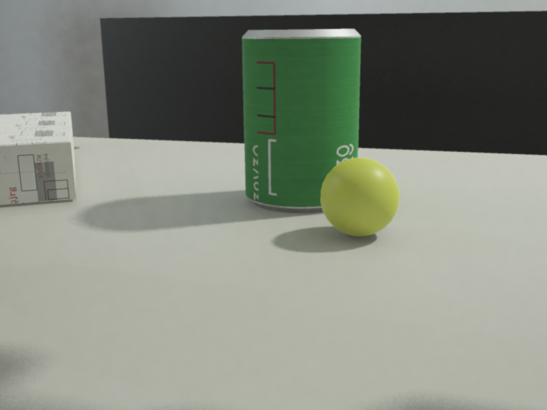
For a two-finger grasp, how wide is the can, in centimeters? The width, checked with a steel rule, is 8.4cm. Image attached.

8.4 cm.

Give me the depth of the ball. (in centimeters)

38.9 cm.

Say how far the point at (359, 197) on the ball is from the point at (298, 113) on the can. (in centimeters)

9 cm.

